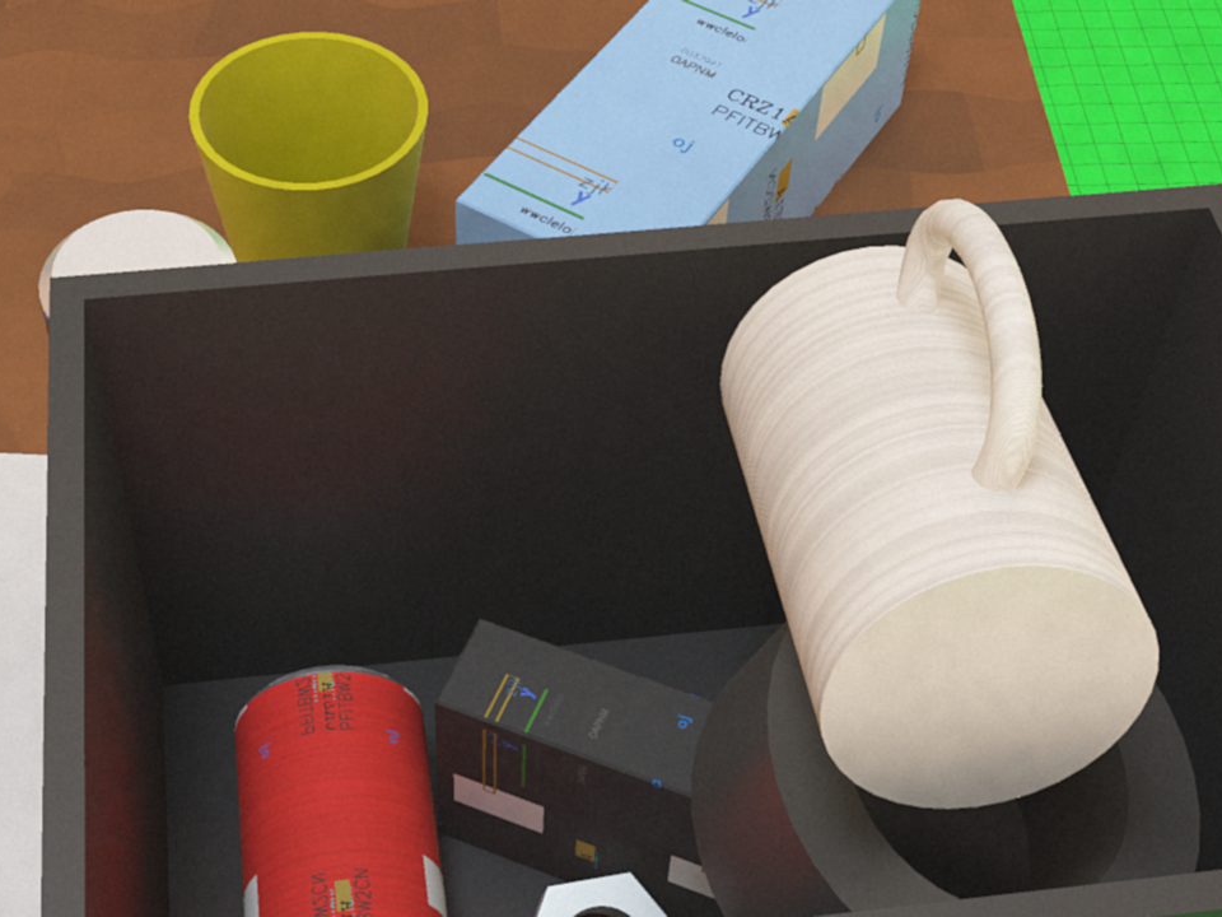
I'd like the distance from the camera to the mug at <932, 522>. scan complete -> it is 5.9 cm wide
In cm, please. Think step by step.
Actual size ~ 5.9 cm (given)
Edge pixels: (774, 576), (1073, 464)
Size in pixels = sqrt((1073 - 774)**2 + (576 - 464)**2) = 319 px
Focal length ~ 2140 px
Distance from the camera = focal length * actual size / size in pixels = 2140 * 5.9 / 319 = 39.6 cm
